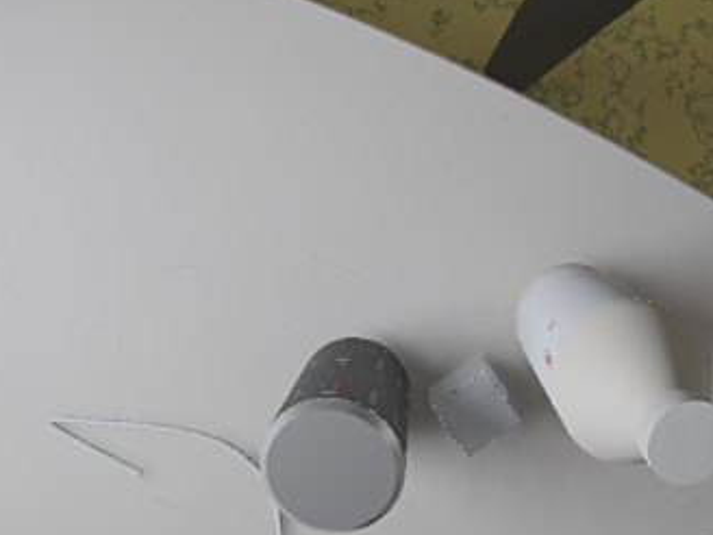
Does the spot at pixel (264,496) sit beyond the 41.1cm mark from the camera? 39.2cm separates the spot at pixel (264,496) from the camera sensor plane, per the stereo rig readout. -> Nope.
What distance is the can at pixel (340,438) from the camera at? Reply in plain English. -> The z-distance from the camera to the can at pixel (340,438) is 26.6cm.
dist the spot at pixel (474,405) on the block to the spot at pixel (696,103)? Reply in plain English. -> The spot at pixel (474,405) on the block and the spot at pixel (696,103) are 98.8cm apart.
